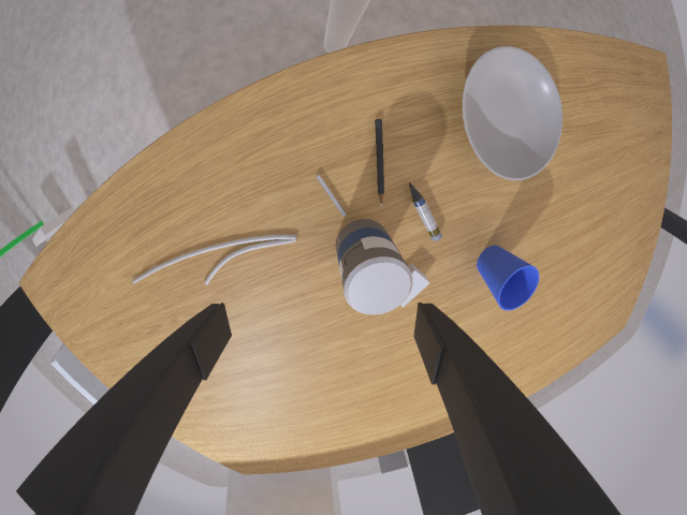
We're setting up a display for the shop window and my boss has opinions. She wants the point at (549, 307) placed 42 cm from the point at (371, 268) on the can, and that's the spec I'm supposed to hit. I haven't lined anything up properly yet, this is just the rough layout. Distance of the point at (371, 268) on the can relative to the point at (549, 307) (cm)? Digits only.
53.4
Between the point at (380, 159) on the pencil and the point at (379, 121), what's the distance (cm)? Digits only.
4.6
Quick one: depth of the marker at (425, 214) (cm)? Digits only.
34.1
